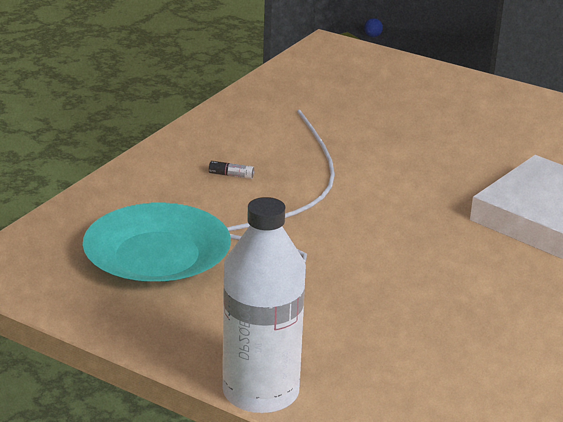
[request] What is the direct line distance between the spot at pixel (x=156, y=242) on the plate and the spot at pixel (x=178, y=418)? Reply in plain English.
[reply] Going straight from the spot at pixel (x=156, y=242) on the plate to the spot at pixel (x=178, y=418) covers 126.7 cm.
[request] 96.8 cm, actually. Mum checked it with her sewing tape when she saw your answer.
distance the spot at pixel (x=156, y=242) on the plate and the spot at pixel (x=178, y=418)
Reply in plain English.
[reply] The spot at pixel (x=156, y=242) on the plate and the spot at pixel (x=178, y=418) are 96.8 cm apart.
